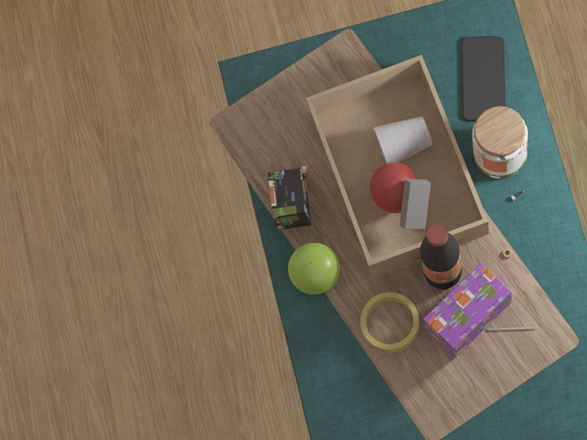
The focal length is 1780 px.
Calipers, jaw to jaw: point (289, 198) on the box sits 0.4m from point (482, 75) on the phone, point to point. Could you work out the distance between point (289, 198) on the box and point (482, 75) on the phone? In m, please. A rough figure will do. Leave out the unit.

0.4

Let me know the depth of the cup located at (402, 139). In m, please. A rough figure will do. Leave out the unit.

2.9

